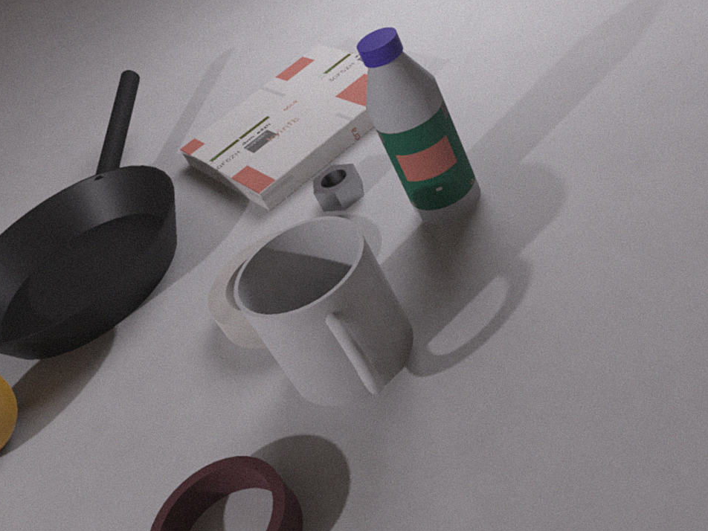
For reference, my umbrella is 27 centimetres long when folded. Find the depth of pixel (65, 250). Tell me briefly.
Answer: Approximately 87.9 centimetres.
